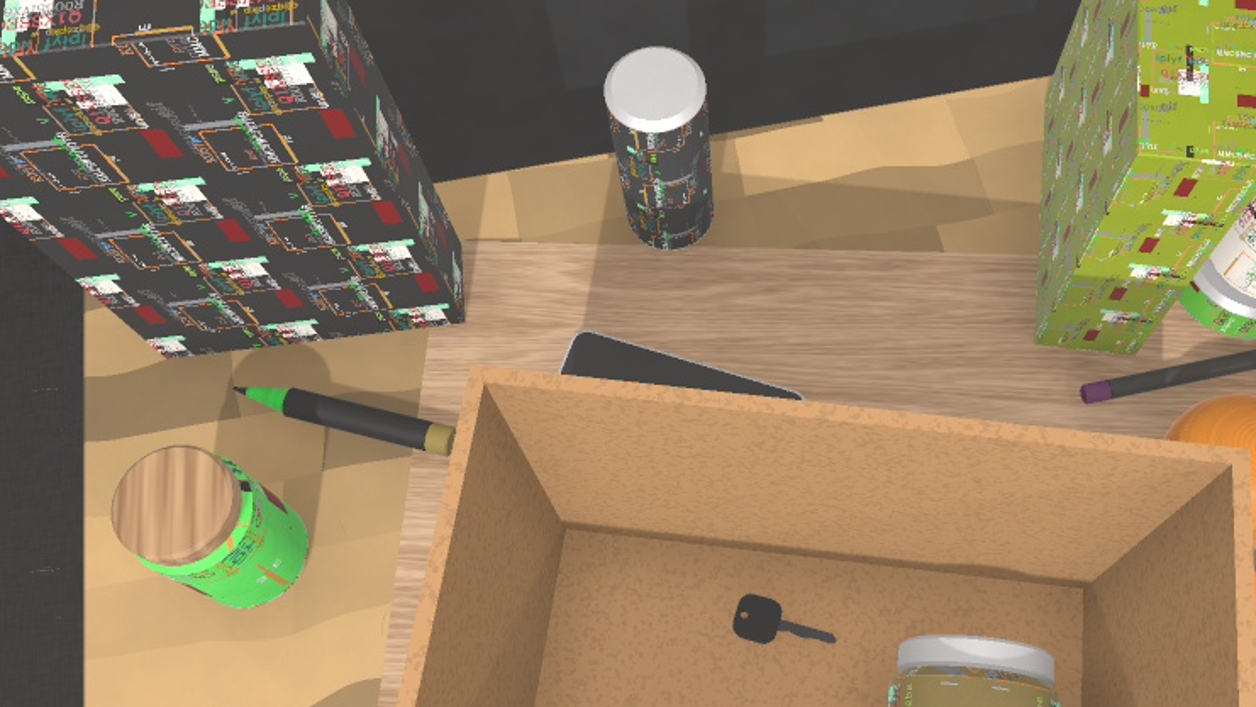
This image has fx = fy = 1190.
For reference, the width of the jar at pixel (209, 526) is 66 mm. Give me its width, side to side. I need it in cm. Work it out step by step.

Physical size = 6.6 cm (from the question)
Answer: 6.6 cm
